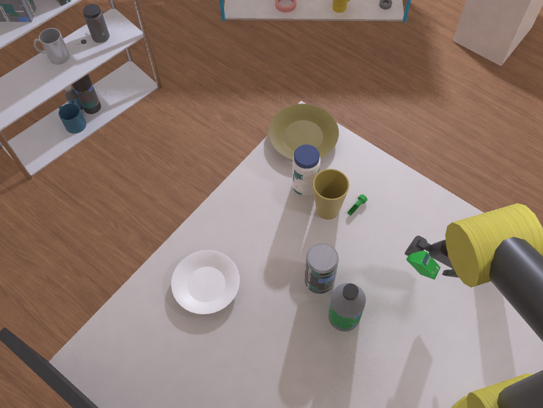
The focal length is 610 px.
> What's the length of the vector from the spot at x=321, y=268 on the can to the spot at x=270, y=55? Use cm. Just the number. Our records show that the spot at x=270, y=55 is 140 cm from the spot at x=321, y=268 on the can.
140
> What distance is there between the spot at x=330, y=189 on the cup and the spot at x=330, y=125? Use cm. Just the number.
15.6
